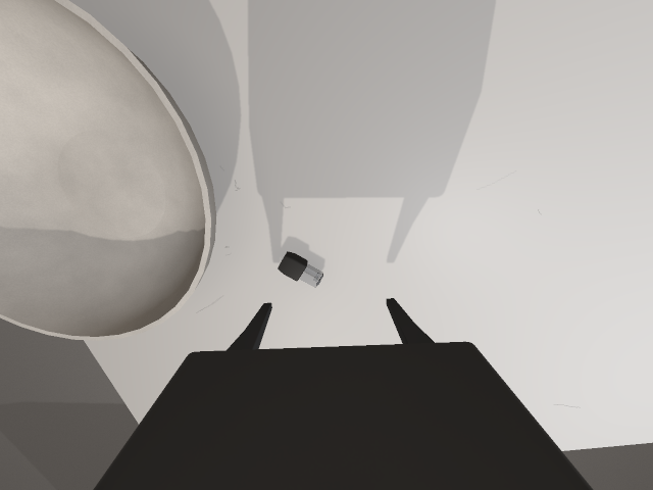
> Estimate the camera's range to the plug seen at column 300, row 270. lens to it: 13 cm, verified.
13 cm
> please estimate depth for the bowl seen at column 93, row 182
12.2 cm
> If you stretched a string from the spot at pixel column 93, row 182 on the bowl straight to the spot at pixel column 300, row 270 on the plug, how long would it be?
11.9 cm
